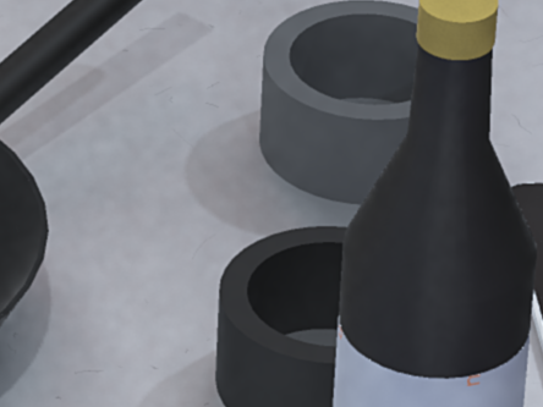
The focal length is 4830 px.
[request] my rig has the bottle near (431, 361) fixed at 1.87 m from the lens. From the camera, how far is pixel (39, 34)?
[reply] ~2.23 m.
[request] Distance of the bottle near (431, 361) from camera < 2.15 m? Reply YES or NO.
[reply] YES.
